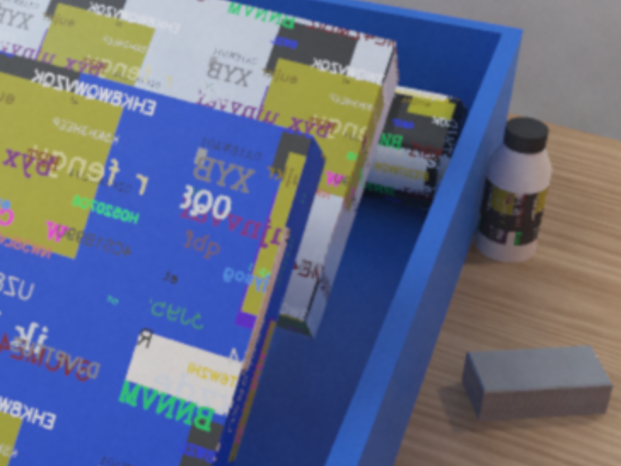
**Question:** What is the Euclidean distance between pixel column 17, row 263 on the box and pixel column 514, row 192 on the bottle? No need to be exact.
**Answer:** I'd say 43 cm.

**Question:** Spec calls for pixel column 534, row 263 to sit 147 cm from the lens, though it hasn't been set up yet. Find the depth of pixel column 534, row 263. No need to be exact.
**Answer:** 94 cm from the camera.

